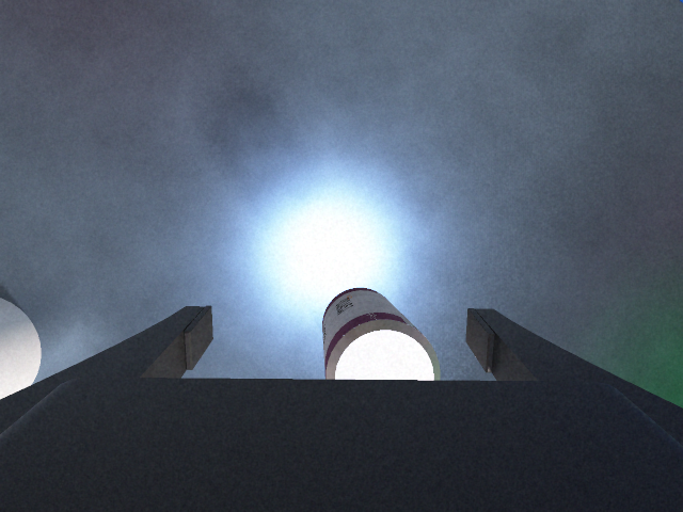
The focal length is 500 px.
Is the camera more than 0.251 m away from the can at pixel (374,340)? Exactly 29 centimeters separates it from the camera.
Yes.
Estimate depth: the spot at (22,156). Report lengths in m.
0.442 m.
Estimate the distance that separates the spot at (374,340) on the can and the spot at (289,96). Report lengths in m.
0.26 m.
